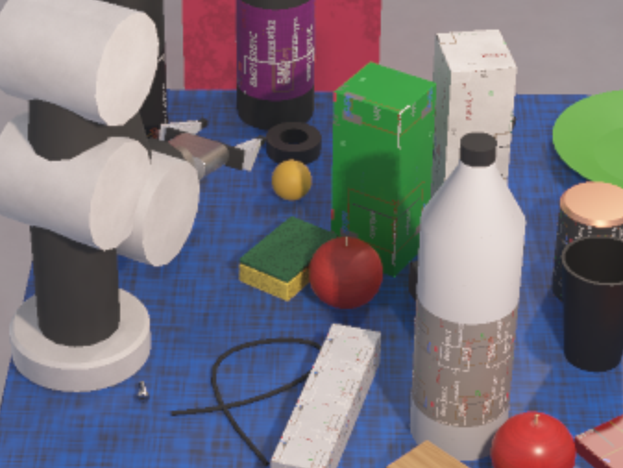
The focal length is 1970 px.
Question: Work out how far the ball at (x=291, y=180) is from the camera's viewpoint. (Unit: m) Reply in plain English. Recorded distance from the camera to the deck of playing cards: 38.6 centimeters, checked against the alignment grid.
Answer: Seen from the camera, the ball at (x=291, y=180) lies at a depth of 2.08 meters.

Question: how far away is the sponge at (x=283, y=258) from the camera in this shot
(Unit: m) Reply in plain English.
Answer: The sponge at (x=283, y=258) is at a depth of 1.97 meters.

